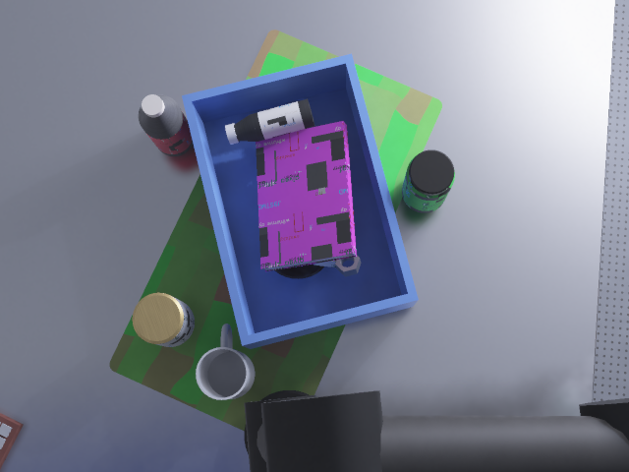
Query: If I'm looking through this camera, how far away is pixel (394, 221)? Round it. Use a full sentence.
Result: Pixel (394, 221) is at a depth of 139 centimetres.
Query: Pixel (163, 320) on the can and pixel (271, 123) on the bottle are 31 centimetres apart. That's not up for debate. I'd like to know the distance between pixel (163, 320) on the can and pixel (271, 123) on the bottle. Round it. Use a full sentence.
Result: A straight line from pixel (163, 320) on the can to pixel (271, 123) on the bottle would be 31 centimetres long.
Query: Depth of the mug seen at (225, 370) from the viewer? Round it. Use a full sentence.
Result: The distance between the lens and the mug seen at (225, 370) is 139 centimetres.
